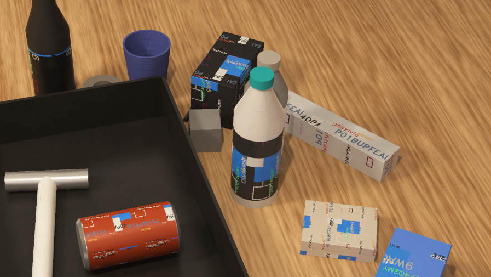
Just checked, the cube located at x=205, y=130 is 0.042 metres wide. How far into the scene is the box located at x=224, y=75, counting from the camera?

1.248 metres

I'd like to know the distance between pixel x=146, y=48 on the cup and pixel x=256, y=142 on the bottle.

0.289 metres

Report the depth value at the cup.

1.304 metres

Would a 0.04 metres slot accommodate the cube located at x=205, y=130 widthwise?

no

